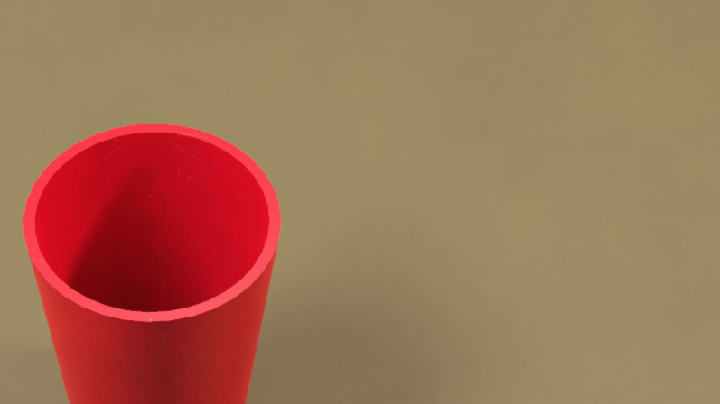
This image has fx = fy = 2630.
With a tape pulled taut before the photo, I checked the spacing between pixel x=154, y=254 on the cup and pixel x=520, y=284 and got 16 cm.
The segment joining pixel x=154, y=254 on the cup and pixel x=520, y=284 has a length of 16 cm.
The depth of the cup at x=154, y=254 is 97 cm.
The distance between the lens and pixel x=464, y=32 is 114 cm.
